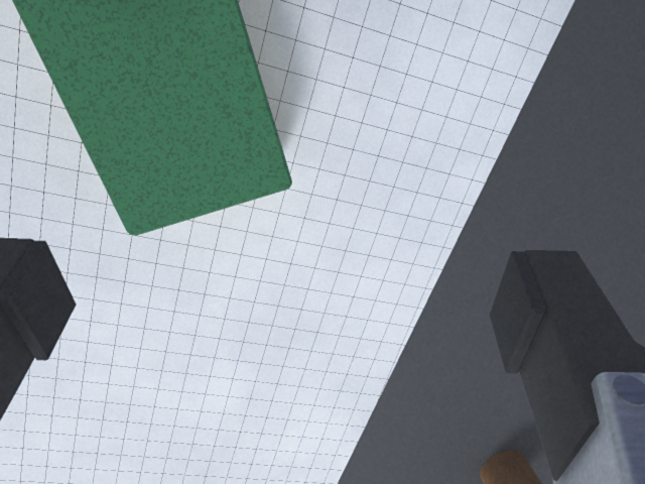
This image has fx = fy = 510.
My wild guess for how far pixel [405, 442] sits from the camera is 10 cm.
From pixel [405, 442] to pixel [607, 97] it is 20.2 cm.
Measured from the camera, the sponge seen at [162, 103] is 15.4 cm away.
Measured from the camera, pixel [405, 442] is 28.7 cm away.
